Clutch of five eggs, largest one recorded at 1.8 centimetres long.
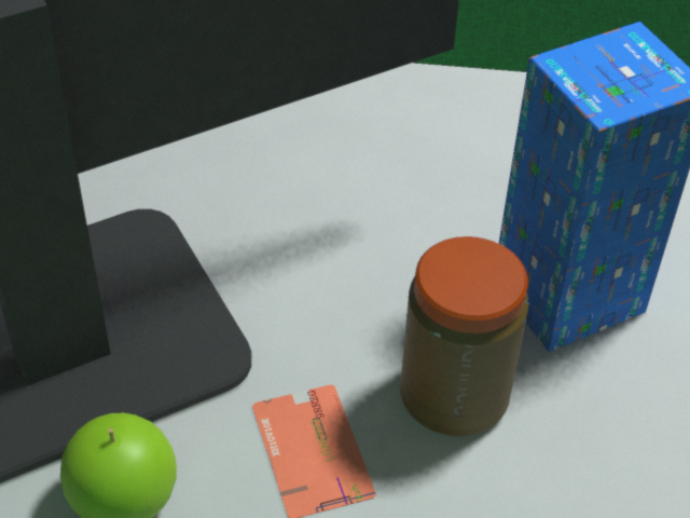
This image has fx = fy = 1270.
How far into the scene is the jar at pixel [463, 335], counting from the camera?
About 70.9 centimetres.
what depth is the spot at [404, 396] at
About 78.3 centimetres.
